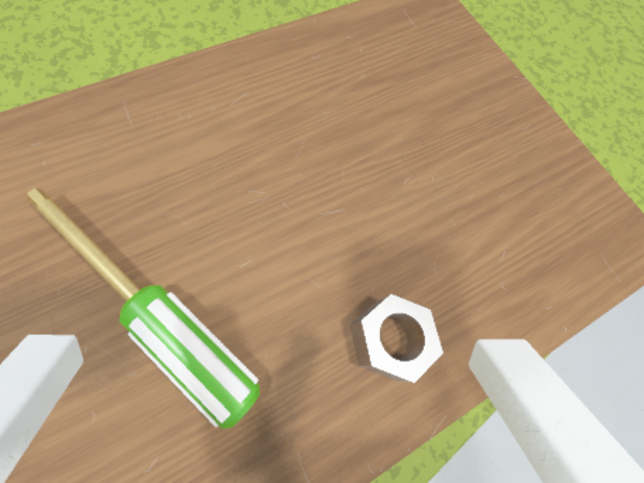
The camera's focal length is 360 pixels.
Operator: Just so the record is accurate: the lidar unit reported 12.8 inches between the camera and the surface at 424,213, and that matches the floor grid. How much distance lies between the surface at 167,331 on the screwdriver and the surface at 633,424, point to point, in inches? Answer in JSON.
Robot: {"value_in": 65.8}
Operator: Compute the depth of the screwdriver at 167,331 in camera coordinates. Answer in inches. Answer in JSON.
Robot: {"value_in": 8.3}
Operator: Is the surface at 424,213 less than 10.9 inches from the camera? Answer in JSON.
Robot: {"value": false}
